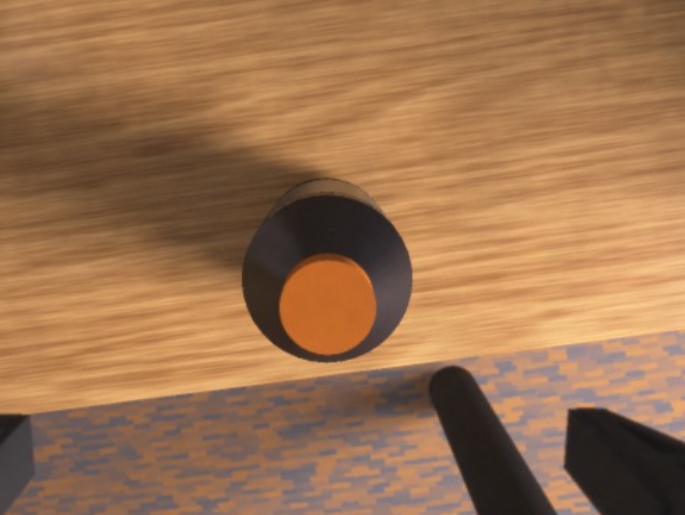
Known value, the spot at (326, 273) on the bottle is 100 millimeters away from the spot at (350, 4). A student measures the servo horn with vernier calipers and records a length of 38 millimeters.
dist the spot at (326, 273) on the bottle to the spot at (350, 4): 100 millimeters
